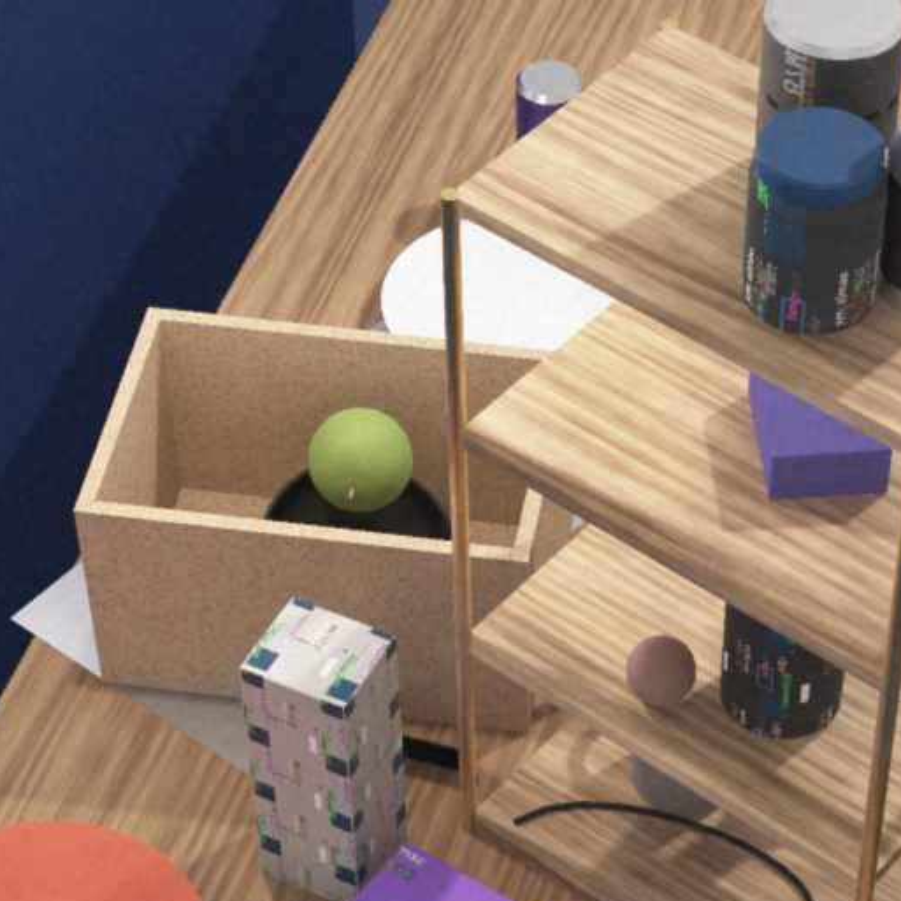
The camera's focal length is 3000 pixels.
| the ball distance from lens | 1.79 m |
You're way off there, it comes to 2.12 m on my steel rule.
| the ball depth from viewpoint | 2.12 m |
